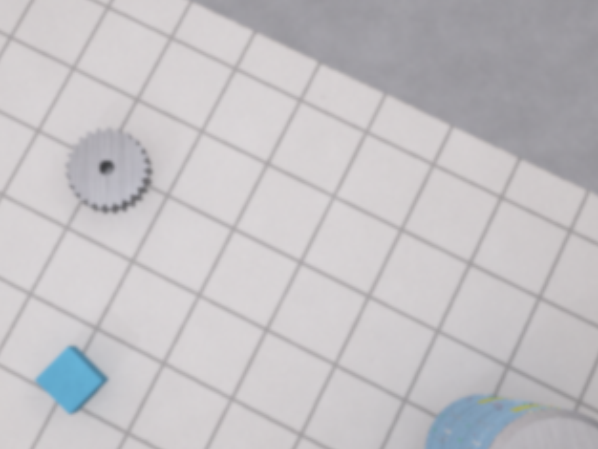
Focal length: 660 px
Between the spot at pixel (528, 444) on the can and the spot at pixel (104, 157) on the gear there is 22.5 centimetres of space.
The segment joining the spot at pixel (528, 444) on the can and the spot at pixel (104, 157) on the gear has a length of 22.5 centimetres.
